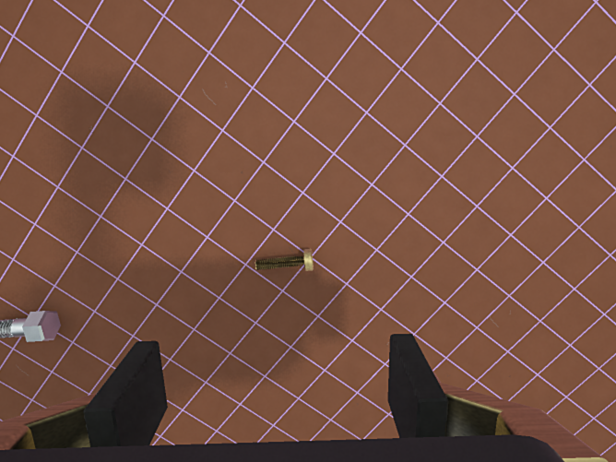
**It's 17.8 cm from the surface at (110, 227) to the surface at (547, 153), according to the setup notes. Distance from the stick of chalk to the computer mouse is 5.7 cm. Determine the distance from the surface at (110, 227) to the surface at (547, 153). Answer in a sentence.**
The vector from the surface at (110, 227) to the surface at (547, 153) has a length of 17.8 cm.

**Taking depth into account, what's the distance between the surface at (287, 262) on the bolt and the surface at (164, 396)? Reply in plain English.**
Straight-line distance, the surface at (287, 262) on the bolt to the surface at (164, 396): 7.1 cm.

